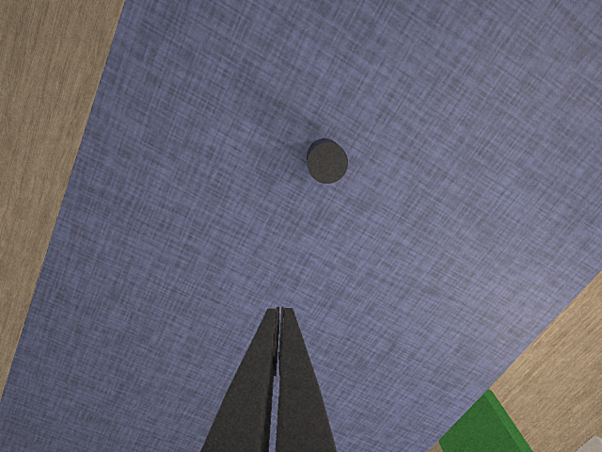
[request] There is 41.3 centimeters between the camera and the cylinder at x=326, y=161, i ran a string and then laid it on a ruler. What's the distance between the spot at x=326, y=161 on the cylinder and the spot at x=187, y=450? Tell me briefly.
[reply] Straight line: 67.7 centimeters.
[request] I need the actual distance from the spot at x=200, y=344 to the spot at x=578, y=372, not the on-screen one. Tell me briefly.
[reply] Straight line: 205.7 centimeters.
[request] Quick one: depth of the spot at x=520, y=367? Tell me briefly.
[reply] Depth: 169.2 centimeters.
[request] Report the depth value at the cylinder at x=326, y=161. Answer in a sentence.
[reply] The stated value is 41.3 centimeters.
